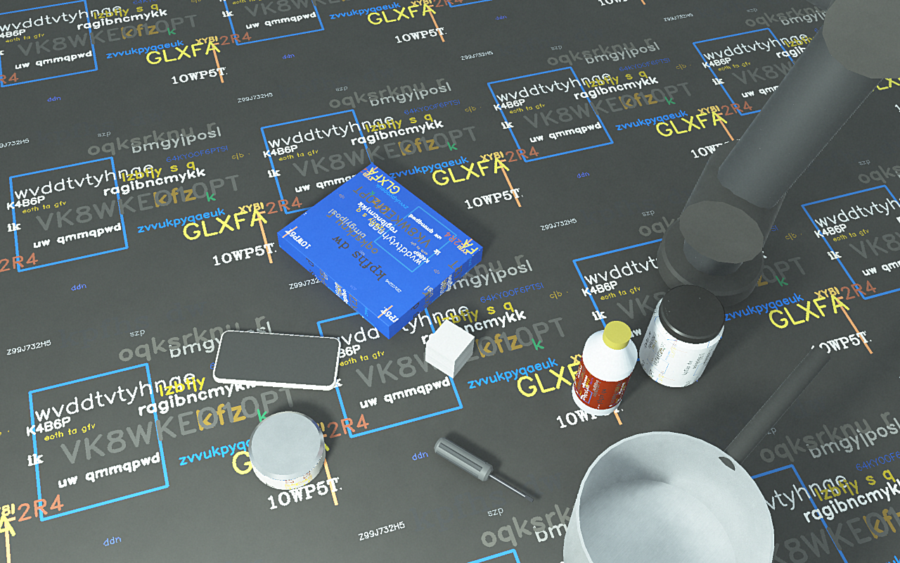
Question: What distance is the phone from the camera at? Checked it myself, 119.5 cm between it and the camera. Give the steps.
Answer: Depth ≈ 119.5 cm (your figure)
There's nothing to calculate: the depth is 119.5 cm.
